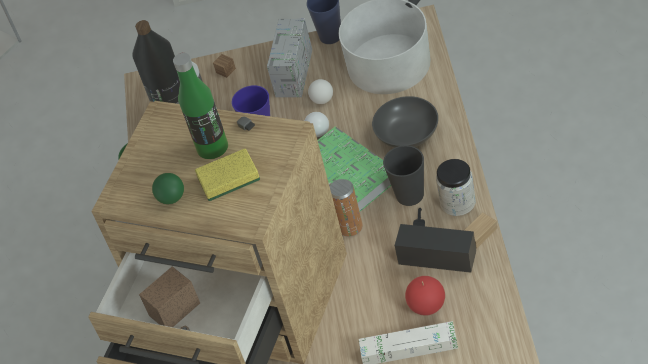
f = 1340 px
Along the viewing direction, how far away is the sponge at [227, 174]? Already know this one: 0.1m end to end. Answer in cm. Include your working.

Actual size ~ 10.0 cm (given)
Edge pixels: (201, 185), (253, 163)
Size in the image = sqrt((253 - 201)**2 + (185 - 163)**2) = 56 px
Distance from the camera = focal length * actual size / size in the image = 1340 * 10.0 / 56 = 239.3 cm
